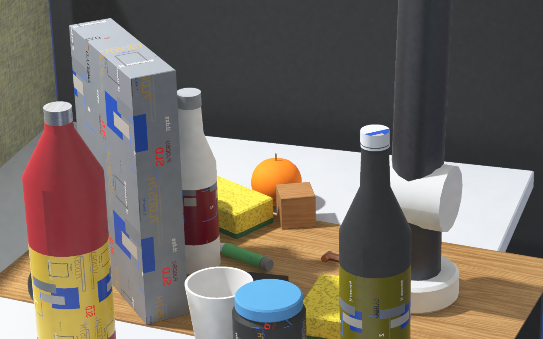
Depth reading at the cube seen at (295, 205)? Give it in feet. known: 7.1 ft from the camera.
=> 7.1 ft
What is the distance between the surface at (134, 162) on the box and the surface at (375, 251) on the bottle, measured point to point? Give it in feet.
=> 1 ft
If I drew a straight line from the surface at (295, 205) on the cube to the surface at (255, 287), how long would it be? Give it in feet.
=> 1.4 ft
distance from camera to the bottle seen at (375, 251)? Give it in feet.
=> 5.6 ft
